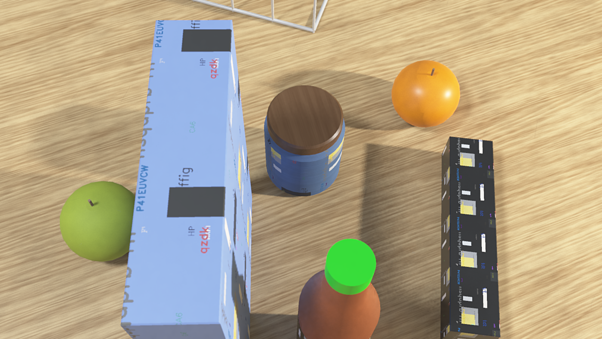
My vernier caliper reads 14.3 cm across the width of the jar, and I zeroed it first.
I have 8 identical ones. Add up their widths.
114.4 cm
